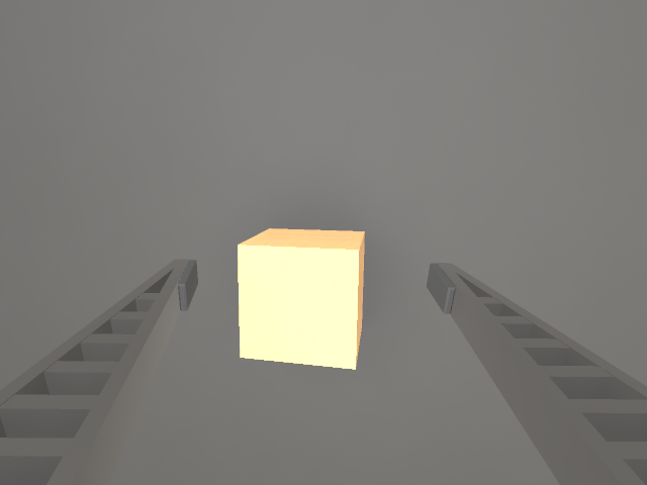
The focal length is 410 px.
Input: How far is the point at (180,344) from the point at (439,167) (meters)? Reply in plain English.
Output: approx 0.161 metres
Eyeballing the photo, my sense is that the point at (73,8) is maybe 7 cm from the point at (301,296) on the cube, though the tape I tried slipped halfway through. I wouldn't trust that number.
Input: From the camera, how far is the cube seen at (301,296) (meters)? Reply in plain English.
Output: Maybe 0.158 metres.
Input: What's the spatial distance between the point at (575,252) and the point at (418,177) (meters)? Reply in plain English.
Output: About 0.073 metres apart.
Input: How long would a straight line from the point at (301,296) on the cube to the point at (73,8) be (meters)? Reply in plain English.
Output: approx 0.187 metres
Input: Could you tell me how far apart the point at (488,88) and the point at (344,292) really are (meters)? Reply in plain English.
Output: The distance is about 0.107 metres.
